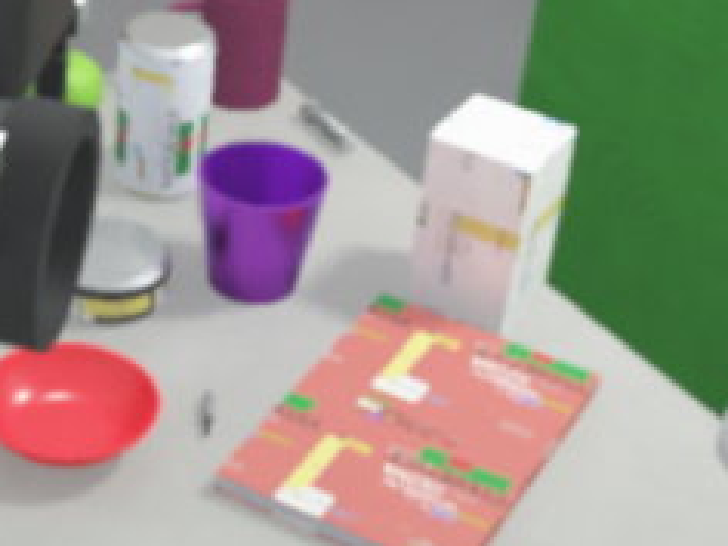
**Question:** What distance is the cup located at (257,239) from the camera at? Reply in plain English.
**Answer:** The cup located at (257,239) has a depth from the camera of 1.28m.

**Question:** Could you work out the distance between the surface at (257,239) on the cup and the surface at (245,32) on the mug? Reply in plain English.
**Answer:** From the surface at (257,239) on the cup to the surface at (245,32) on the mug it is 0.27m.

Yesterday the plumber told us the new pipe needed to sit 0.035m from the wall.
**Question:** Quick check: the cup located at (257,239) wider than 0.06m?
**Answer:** yep

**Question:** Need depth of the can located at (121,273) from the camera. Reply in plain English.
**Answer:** The can located at (121,273) has a depth from the camera of 1.28m.

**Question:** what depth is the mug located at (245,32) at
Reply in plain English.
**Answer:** The depth of the mug located at (245,32) is 1.49m.

